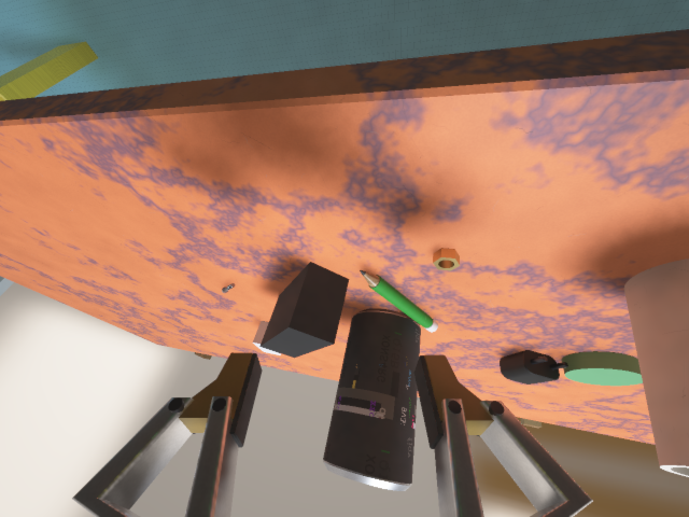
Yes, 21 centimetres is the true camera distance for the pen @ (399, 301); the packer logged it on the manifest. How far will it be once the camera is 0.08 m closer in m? That would be 0.13 m.
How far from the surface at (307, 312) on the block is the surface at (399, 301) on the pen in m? Straight line: 0.072 m.
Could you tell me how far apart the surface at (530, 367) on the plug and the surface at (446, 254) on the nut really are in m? It comes to 0.176 m.
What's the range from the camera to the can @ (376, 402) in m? It's 0.204 m away.
